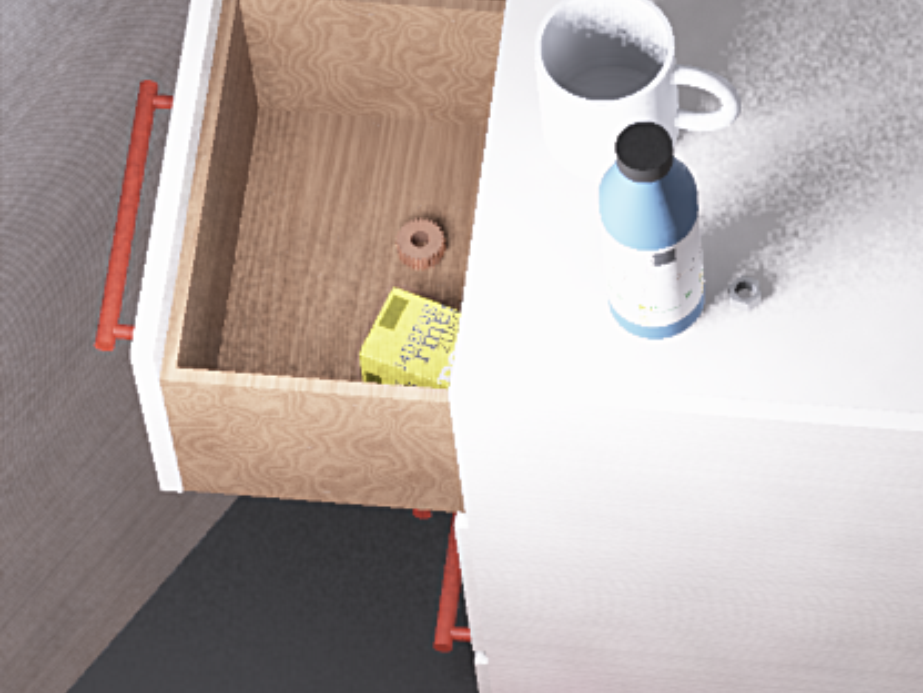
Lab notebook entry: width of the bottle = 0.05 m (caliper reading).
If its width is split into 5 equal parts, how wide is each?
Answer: 0.01 m
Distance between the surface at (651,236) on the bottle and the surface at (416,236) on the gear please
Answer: 0.34 m
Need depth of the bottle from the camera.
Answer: 3.46 m
